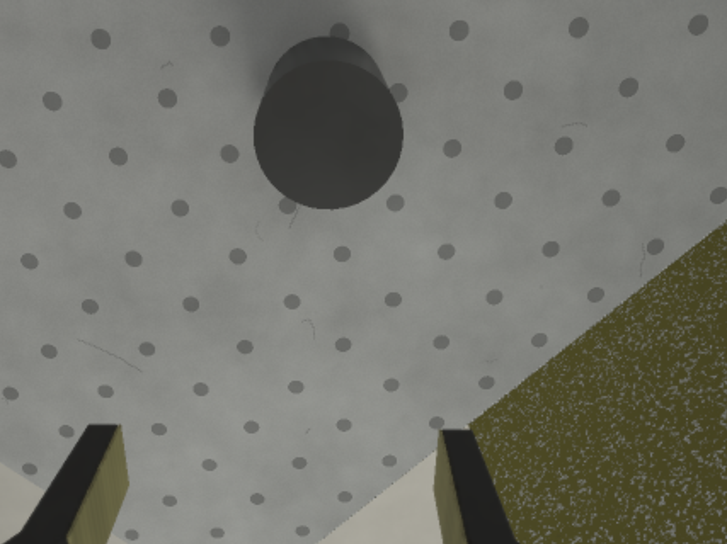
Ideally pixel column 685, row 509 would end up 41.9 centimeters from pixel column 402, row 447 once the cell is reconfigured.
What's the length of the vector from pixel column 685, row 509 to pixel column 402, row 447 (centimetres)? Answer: 42.7 centimeters
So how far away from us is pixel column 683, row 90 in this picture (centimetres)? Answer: 28.7 centimeters
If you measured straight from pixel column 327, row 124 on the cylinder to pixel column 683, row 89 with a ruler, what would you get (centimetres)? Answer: 15 centimeters
